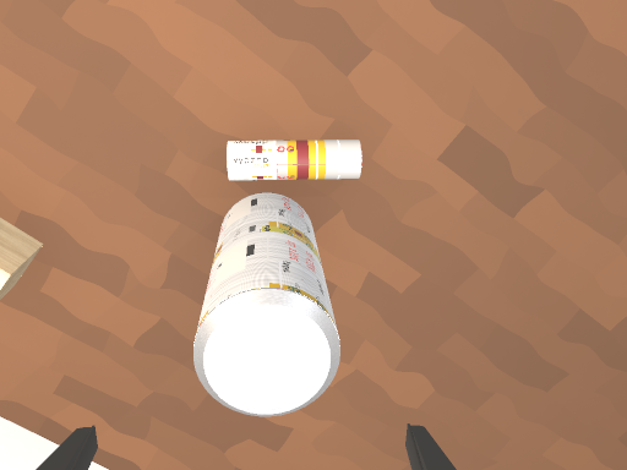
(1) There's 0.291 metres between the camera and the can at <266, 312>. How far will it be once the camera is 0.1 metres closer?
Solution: 0.191 metres
